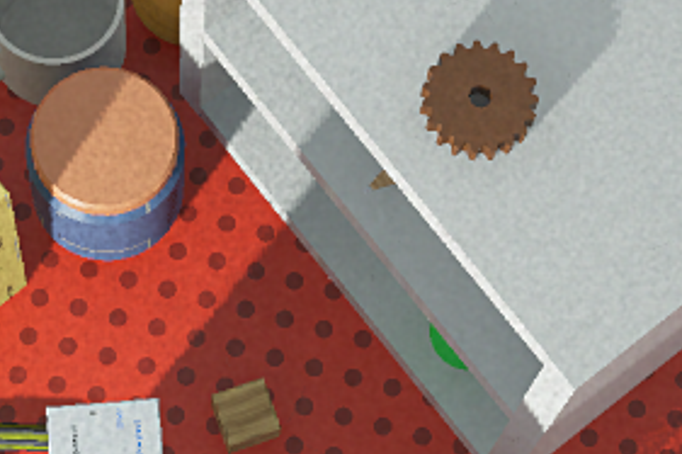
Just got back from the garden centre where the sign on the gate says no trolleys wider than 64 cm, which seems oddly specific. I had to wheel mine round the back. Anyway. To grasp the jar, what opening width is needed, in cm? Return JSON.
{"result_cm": 8}

